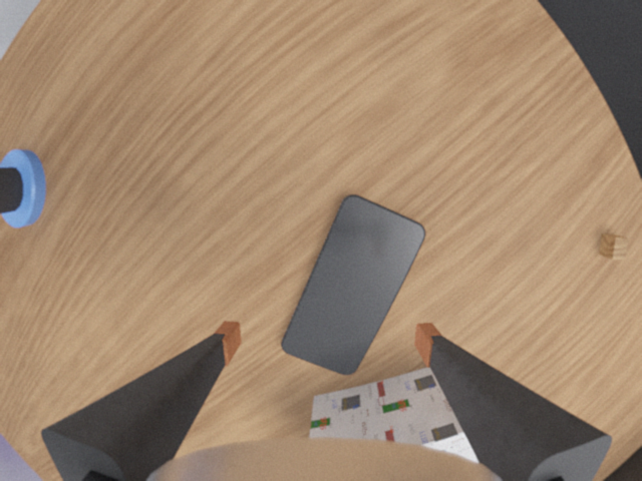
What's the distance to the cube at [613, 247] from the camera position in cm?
Estimated at 23.3 cm.
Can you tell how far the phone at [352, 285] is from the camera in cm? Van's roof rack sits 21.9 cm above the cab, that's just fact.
About 26.5 cm.
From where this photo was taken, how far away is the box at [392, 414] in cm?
I'd say 23.7 cm.
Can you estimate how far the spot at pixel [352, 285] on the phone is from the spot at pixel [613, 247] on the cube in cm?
My estimate is 26.5 cm.
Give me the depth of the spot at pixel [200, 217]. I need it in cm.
26.9 cm.
